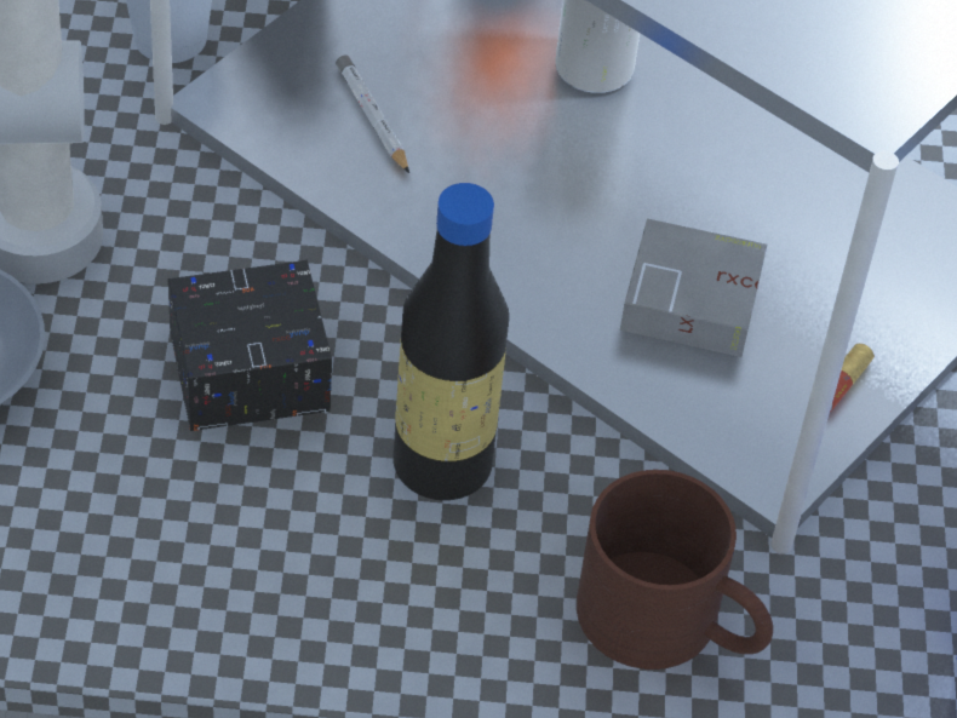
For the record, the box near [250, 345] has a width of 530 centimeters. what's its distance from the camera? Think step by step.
530 centimeters can't be right, so I'll go by the picture.
Actual span ~ 9.1 cm
Endpoints: (174, 355), (325, 334)
Span in pixels = sqrt((325 - 174)**2 + (355 - 334)**2) = 152 px
Focal length ~ 2640 px
Distance from the camera = focal length * actual span / span in pixels = 2640 * 9.1 / 152 = 158.1 cm
